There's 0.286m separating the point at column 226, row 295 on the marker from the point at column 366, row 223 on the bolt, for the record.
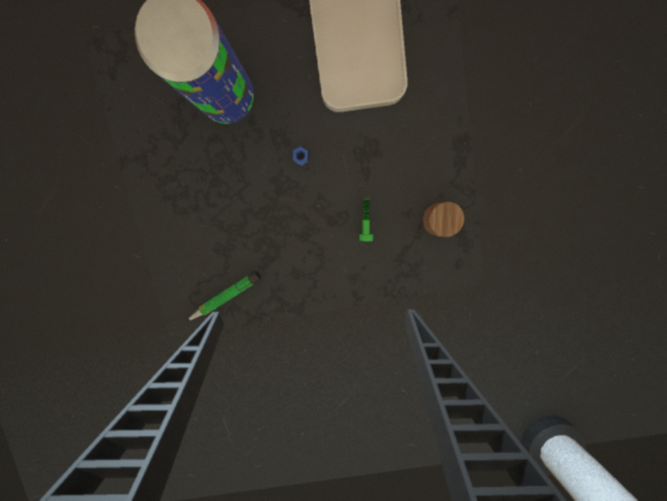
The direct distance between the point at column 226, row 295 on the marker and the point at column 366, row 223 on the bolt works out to 0.286m.
